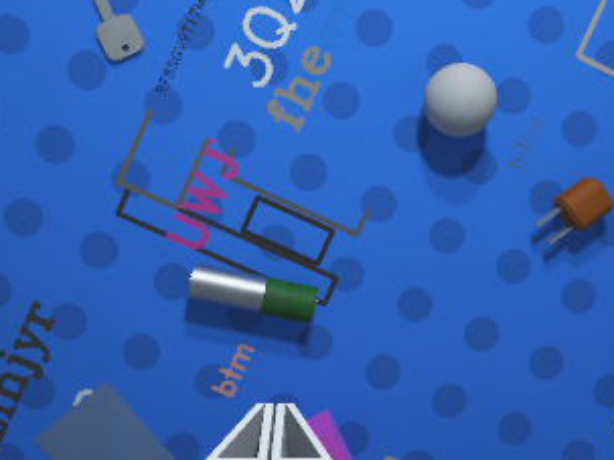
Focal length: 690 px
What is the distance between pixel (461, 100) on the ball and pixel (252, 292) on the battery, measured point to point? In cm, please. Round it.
approx. 15 centimetres

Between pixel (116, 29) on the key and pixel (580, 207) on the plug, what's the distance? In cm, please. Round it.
approx. 28 centimetres

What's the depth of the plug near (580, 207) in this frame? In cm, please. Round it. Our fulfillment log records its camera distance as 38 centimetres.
38 centimetres

